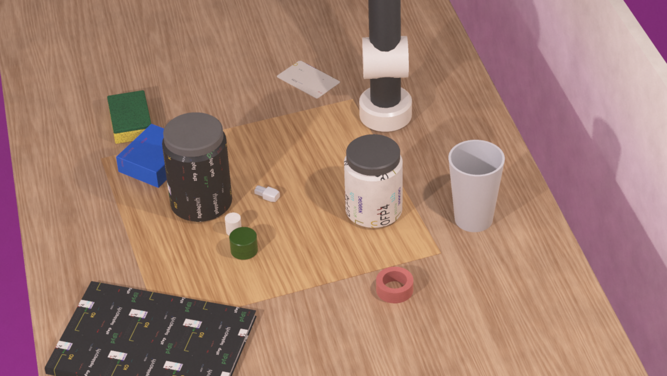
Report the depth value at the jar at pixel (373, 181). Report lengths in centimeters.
Approx. 199 cm.
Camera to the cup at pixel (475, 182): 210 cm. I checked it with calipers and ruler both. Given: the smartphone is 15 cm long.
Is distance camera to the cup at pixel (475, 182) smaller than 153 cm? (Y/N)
N.
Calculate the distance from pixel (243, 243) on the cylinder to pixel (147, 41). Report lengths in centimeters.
Approx. 57 cm.
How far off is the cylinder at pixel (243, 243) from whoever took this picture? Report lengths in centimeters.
Approx. 213 cm.
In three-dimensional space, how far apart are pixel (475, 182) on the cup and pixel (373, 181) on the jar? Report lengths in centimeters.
Approx. 14 cm.
